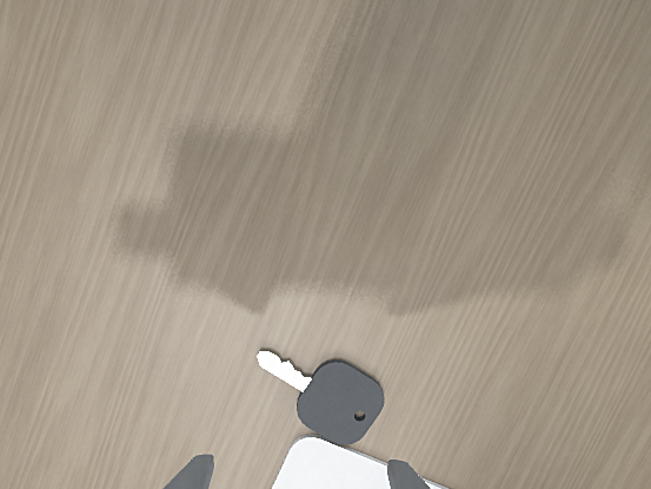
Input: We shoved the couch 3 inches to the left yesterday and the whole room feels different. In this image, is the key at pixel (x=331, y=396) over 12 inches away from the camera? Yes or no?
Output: No.
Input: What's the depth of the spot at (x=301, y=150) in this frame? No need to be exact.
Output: Around 7 inches.
